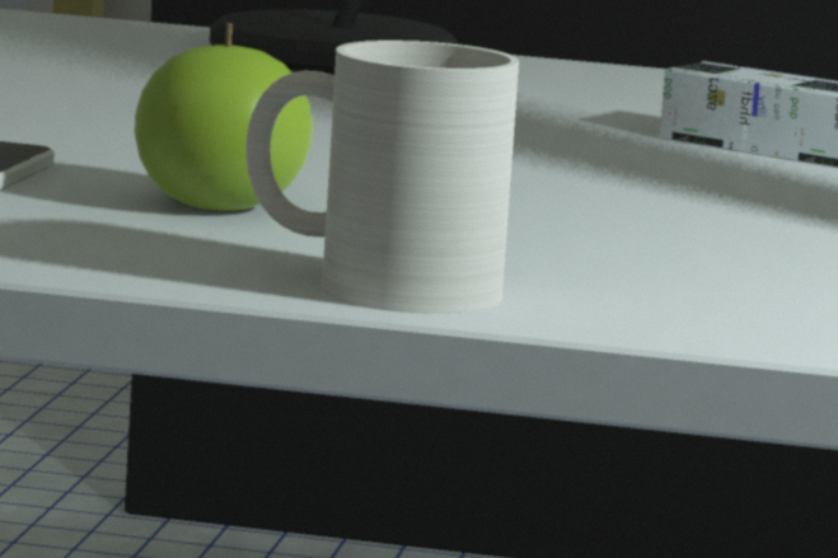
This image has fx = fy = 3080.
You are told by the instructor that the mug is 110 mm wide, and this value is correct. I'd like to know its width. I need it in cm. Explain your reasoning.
Real size = 11.0 cm (your figure)
No estimate is needed, so the answer is 11.0 cm.
